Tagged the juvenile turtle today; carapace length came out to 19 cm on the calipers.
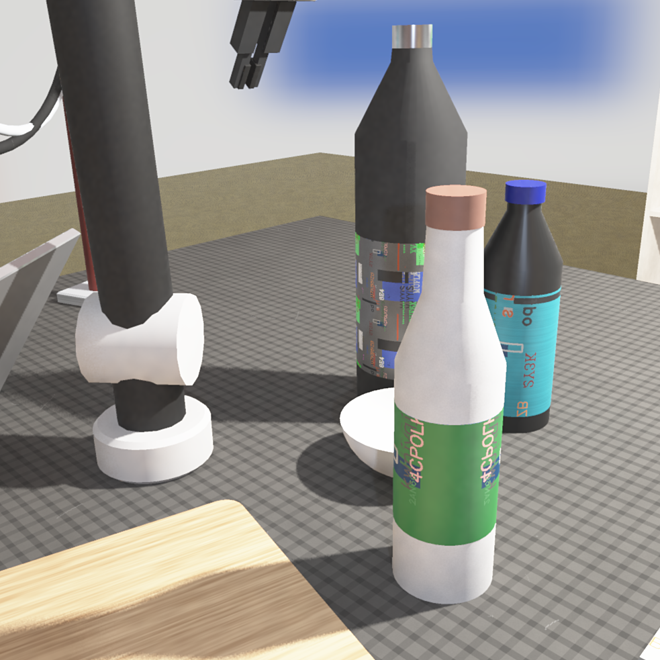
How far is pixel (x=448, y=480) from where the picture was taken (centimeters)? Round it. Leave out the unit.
41
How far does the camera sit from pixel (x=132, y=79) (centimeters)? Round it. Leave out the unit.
47
